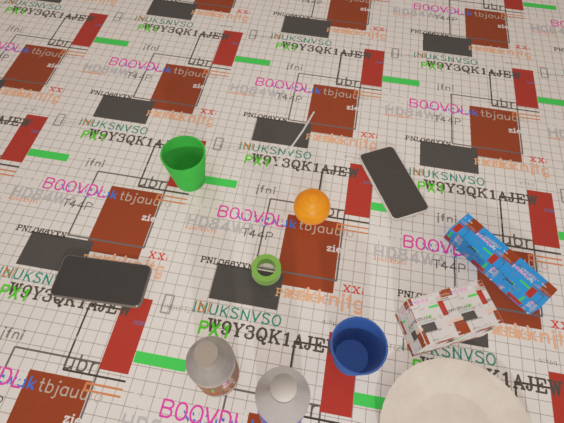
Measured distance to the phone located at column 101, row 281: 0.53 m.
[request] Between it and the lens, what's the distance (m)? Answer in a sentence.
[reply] I'll go with the given 0.53 m.
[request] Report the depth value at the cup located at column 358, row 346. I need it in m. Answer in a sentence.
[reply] The camera is 0.499 m from the cup located at column 358, row 346.
